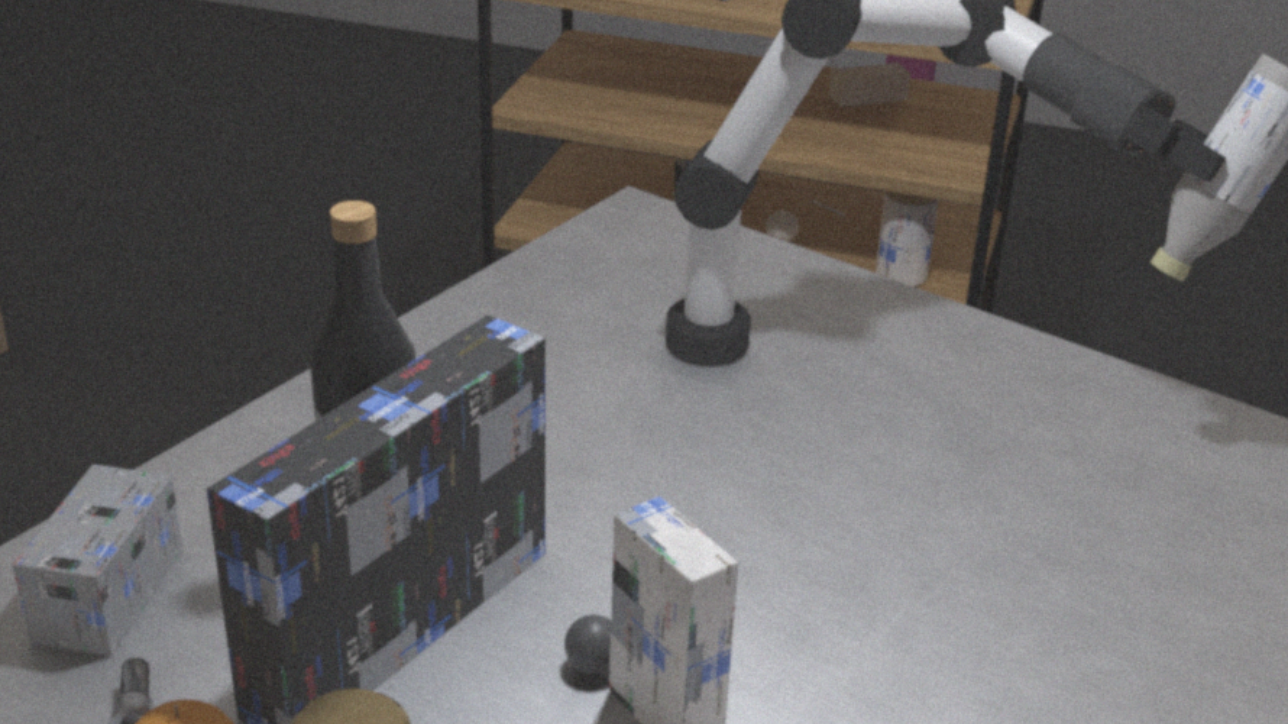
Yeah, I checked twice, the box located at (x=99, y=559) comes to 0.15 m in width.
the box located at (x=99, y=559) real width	0.15 m
